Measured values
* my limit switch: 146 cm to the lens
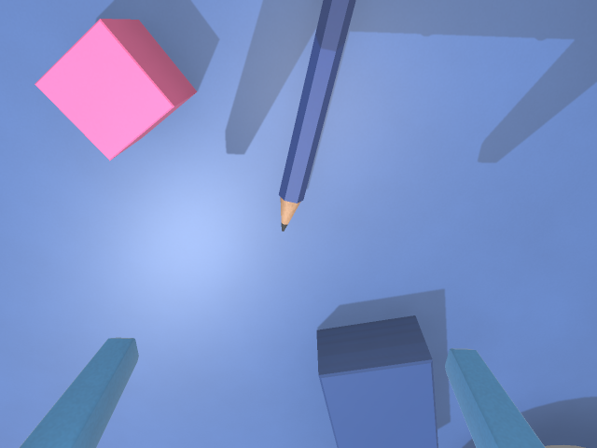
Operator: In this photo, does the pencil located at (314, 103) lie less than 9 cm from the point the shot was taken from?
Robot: No
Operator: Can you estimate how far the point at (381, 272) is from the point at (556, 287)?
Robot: Roughly 8 cm.
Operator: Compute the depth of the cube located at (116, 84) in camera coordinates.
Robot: Approximately 11 cm.
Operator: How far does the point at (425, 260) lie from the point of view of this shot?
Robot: That's 17 cm.
